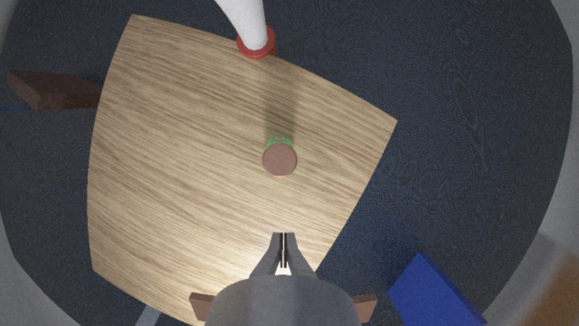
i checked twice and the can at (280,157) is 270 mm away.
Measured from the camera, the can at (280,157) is 270 mm away.
